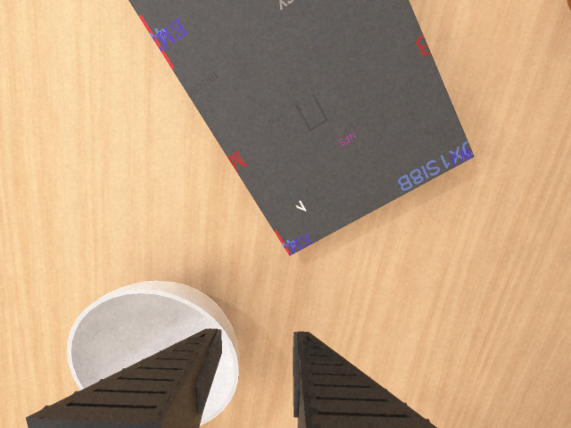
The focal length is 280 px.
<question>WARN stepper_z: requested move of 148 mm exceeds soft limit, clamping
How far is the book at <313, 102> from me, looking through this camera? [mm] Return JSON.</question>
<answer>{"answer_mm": 173}</answer>
